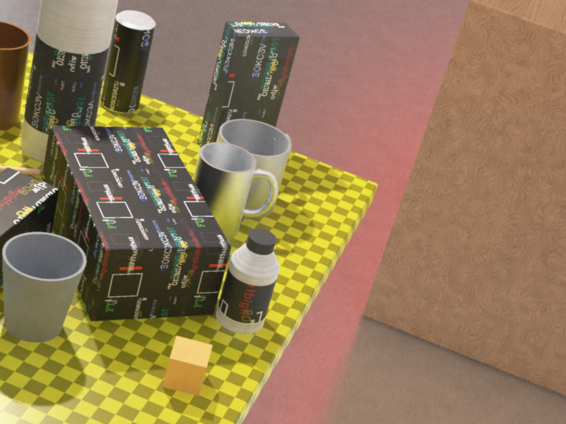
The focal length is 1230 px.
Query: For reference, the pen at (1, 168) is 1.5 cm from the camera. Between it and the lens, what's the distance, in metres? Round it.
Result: It looks closer to 1.5 m, so I'd double-check that 1.5 cm.
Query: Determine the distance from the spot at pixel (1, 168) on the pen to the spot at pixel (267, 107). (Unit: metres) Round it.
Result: About 0.4 m
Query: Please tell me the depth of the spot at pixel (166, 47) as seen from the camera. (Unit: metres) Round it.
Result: About 3.7 m
